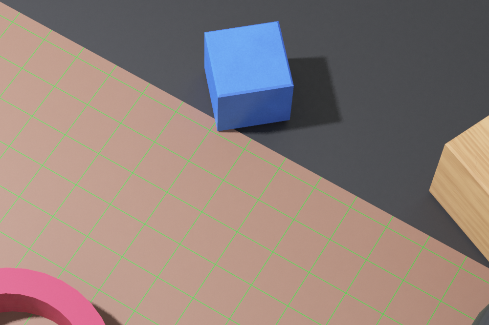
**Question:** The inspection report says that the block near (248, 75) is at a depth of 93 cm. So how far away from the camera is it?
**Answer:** 93 cm

